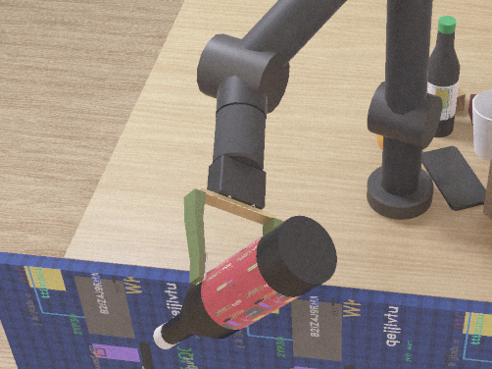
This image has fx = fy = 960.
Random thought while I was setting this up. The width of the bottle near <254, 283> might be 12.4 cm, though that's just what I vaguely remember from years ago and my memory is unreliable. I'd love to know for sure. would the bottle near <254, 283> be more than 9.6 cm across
nope

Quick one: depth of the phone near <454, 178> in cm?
164.6

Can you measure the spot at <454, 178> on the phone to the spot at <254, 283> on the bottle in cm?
71.7

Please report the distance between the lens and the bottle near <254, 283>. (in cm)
99.9

